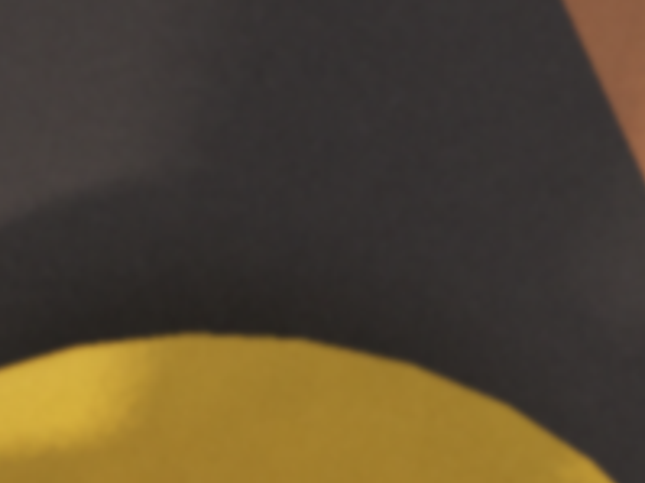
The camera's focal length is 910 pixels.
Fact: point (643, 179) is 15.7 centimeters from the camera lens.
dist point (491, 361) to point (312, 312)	3.1 centimeters
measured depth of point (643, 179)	15.7 centimeters
